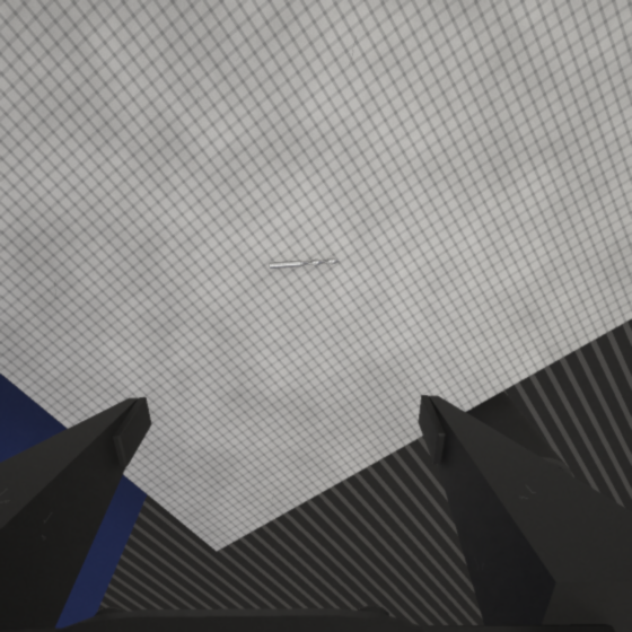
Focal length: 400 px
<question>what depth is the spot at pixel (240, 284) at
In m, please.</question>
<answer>0.346 m</answer>
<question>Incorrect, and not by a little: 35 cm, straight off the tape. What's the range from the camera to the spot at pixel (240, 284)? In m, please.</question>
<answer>0.35 m</answer>
